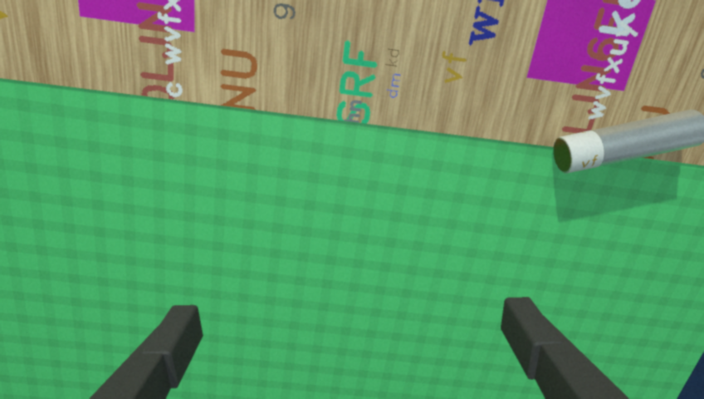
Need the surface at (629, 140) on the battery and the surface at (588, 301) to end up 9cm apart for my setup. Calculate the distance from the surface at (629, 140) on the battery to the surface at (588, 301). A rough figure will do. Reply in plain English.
The Euclidean distance from the surface at (629, 140) on the battery to the surface at (588, 301) measures 8cm.
